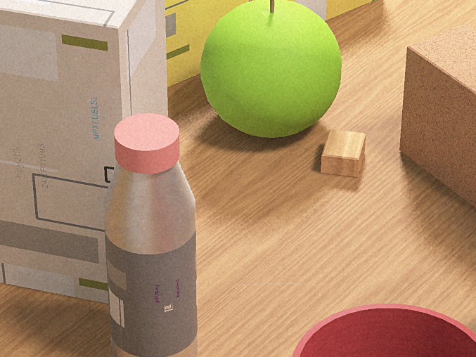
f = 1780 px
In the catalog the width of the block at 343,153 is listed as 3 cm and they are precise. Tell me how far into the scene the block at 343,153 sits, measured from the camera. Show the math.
Real size: about 3.0 cm, as given
Endpoints: (322, 150), (363, 155)
Size in pixels = sqrt((363 - 322)^2 + (155 - 150)^2) = 41 px
Distance from the camera = focal length * real size / size in pixels = 1780 * 3.0 / 41 = 130.2 cm
